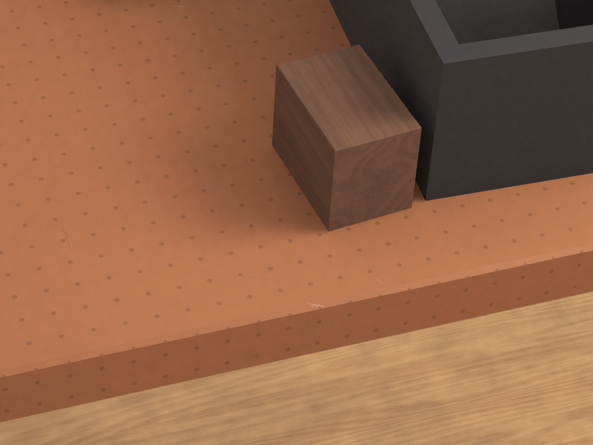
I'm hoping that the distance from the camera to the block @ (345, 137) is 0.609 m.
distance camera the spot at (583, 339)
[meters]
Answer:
~2.009 m.
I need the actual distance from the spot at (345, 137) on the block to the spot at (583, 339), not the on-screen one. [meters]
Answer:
~1.3 m.
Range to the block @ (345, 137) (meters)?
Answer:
~0.751 m.
